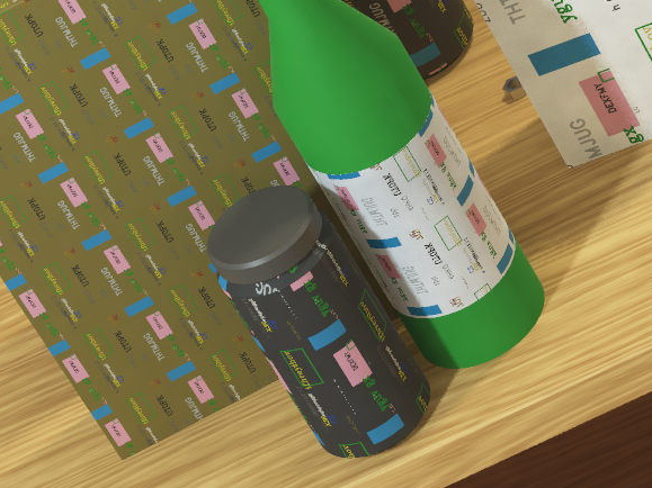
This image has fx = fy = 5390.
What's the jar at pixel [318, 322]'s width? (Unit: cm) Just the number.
7
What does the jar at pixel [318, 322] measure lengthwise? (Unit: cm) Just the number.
16
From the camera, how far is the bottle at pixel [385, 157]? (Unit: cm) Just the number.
283
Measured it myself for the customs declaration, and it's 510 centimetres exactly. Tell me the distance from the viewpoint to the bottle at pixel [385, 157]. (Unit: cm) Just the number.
510
